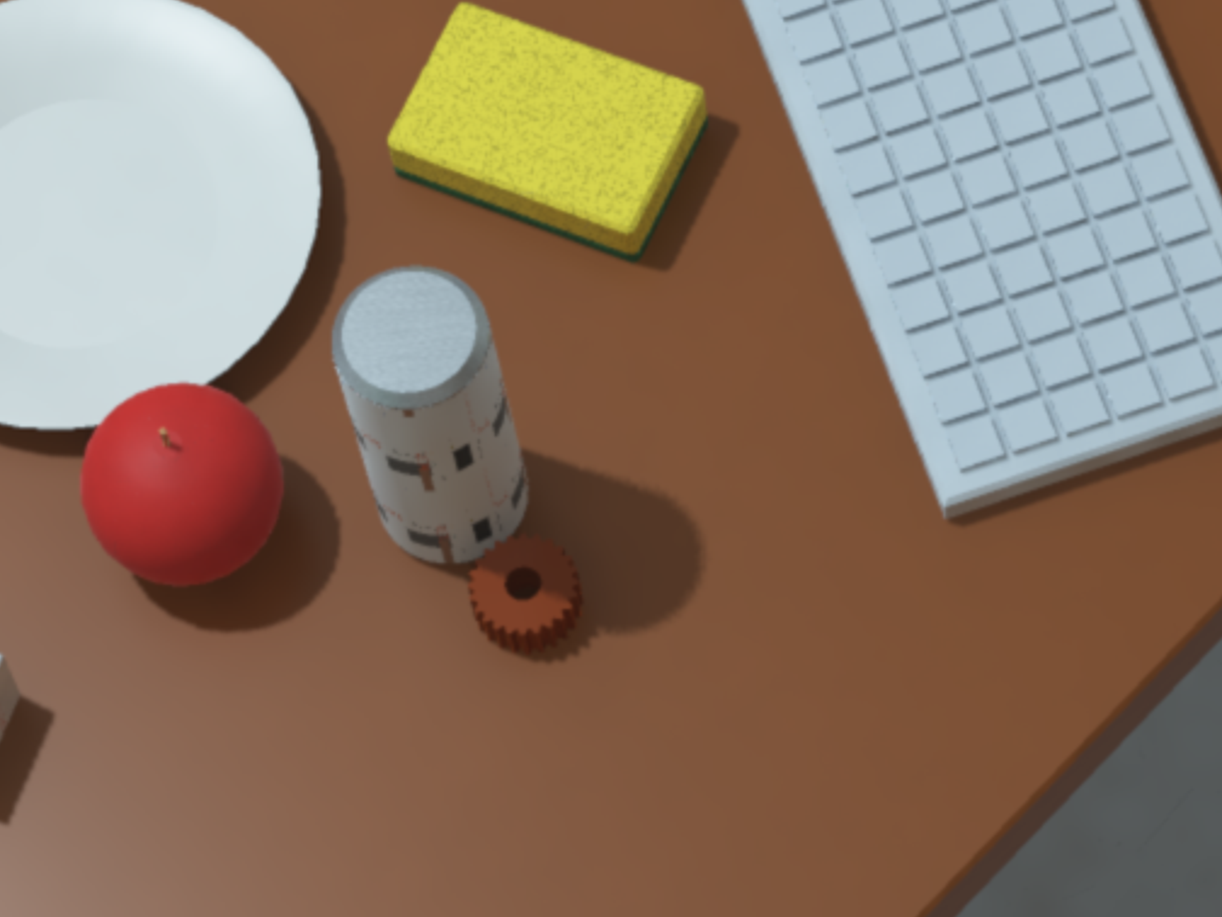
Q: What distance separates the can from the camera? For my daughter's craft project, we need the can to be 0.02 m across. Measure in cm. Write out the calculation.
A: Physical size ≈ 5.1 cm
Opposite edges: (357, 433), (506, 396)
Size in the image = √((506 - 357)² + (433 - 396)²) = 154 px
Focal length ≈ 6560 px
Depth = focal length · physical size / size in the image = 6560 · 5.1 / 154 = 217.2 cm
